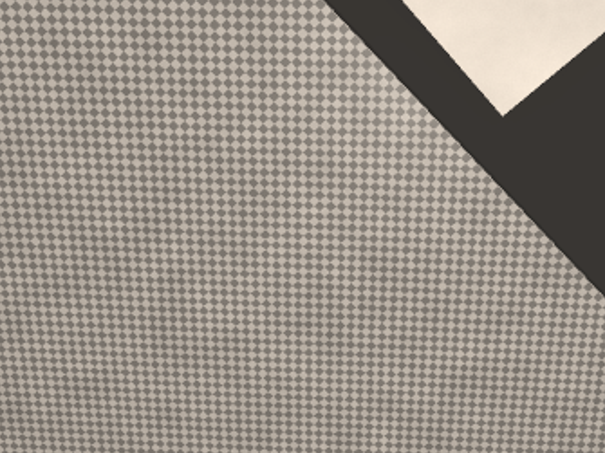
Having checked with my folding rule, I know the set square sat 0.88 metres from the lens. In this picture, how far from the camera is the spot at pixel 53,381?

1.48 metres

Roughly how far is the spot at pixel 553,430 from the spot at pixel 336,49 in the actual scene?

0.72 metres

